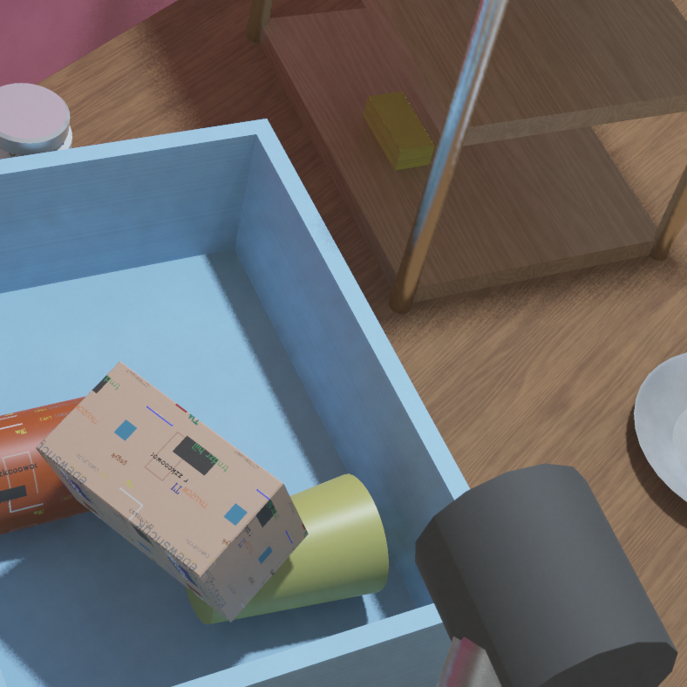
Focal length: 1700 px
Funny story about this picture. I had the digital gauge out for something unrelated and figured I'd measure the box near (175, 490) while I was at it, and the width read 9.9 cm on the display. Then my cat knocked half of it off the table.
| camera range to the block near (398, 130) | 161.9 cm |
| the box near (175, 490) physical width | 9.9 cm |
